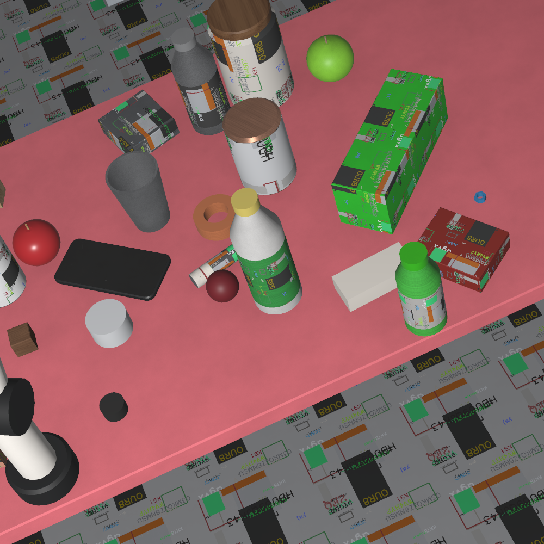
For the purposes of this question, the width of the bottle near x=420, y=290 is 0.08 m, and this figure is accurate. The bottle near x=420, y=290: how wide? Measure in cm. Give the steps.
Physical span = 8.0 cm (from the question)
There's nothing to calculate: the width is 8.0 cm.
